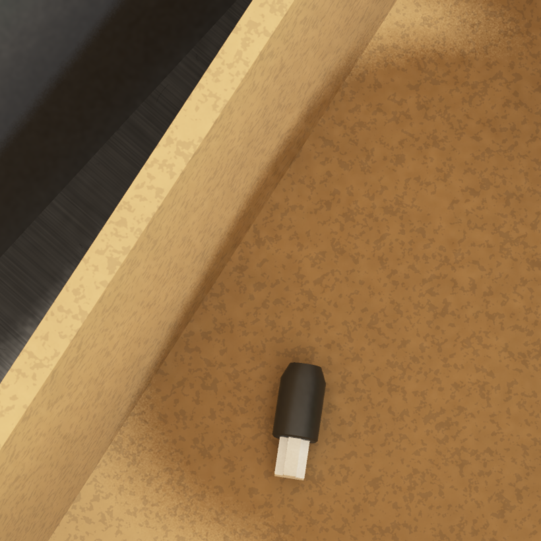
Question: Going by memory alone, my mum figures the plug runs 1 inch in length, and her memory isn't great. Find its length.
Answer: 2 inches

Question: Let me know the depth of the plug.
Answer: 31 inches

